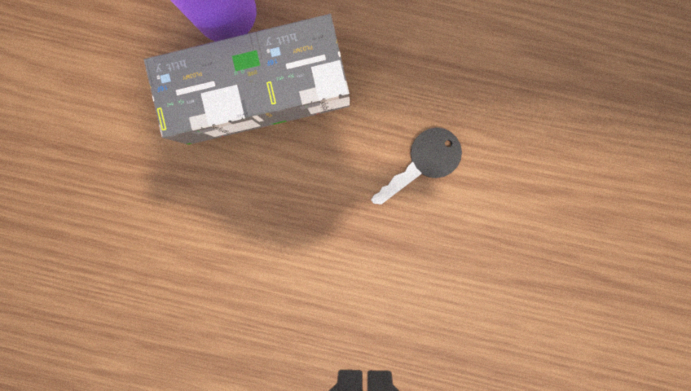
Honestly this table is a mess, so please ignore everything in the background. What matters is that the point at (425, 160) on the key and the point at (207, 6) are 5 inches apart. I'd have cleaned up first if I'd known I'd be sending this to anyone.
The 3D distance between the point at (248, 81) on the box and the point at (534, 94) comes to 5.9 inches.
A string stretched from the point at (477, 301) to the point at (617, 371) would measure 3.3 inches.
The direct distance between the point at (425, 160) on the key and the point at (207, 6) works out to 5 inches.
